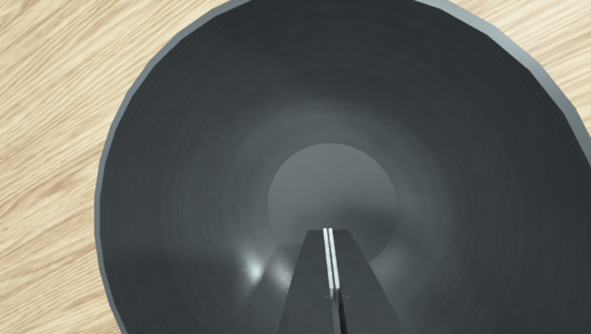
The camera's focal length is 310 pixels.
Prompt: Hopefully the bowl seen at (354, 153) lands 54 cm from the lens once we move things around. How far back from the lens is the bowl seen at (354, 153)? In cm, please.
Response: 16.7 centimeters

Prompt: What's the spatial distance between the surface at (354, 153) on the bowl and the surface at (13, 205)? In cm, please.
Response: 26.6 centimeters

